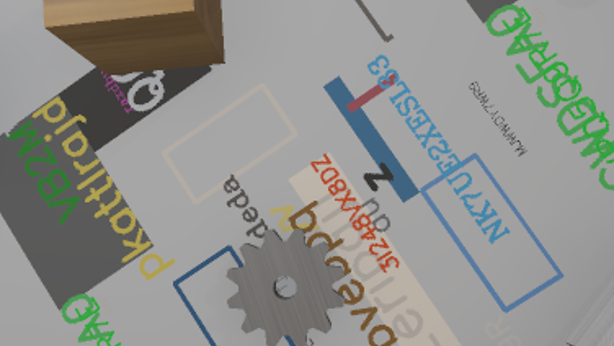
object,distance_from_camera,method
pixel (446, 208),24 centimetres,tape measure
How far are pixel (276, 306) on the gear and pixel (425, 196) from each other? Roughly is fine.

Around 8 centimetres

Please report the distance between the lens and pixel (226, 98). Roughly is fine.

Around 25 centimetres

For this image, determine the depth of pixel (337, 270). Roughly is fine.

Around 23 centimetres

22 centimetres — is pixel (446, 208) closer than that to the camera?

No

